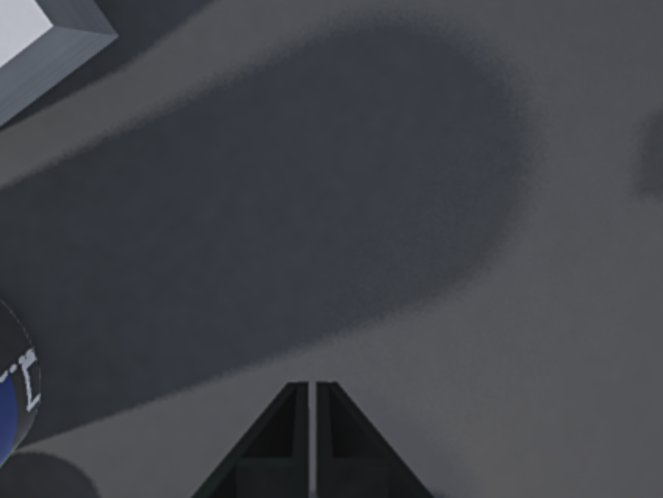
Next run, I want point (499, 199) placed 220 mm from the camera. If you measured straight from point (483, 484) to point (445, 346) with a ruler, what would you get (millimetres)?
47 mm

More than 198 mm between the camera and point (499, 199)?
no

